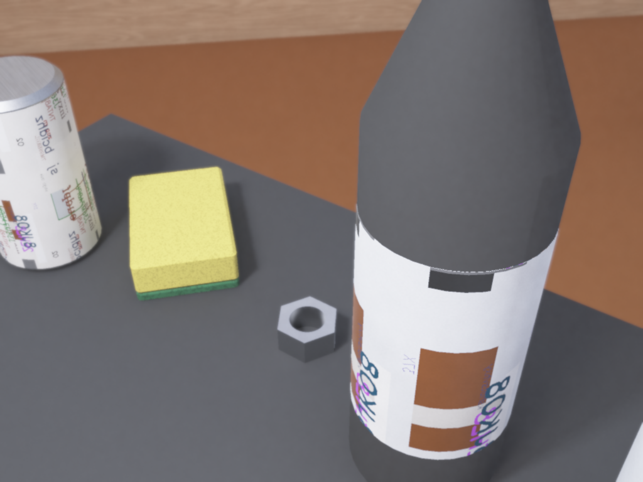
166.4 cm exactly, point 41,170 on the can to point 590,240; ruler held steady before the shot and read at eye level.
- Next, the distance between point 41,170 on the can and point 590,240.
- 166.4 cm.
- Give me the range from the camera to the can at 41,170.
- Roughly 42.8 cm.
